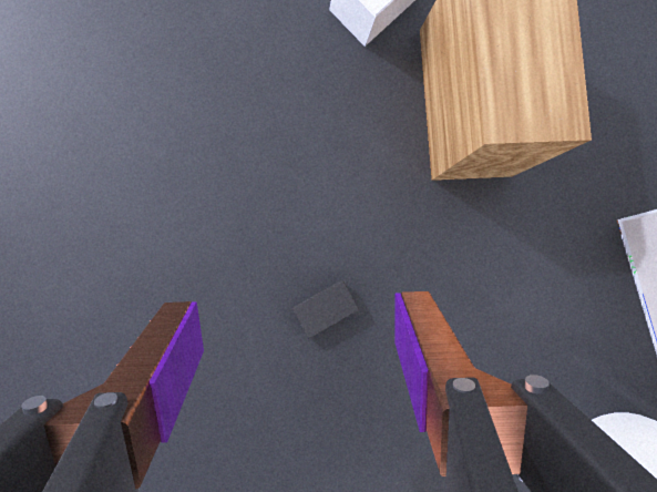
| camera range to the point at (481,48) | 21 cm |
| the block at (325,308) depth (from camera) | 25 cm |
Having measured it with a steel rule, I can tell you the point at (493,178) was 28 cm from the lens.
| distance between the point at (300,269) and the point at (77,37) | 17 cm |
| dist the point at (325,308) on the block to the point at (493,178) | 12 cm |
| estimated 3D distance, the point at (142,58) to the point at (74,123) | 5 cm |
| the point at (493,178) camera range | 28 cm |
